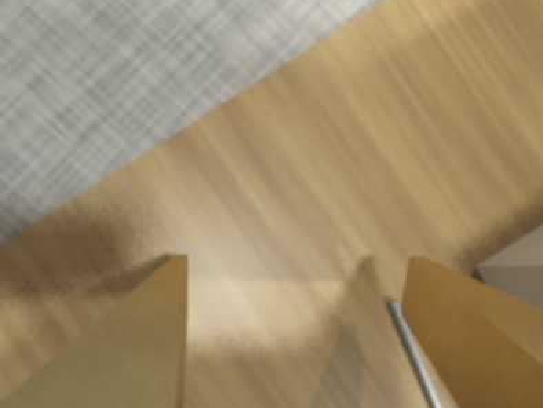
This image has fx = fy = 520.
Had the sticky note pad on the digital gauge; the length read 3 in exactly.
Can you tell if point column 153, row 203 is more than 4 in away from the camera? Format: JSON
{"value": true}
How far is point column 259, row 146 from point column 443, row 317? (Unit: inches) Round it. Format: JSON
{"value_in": 3}
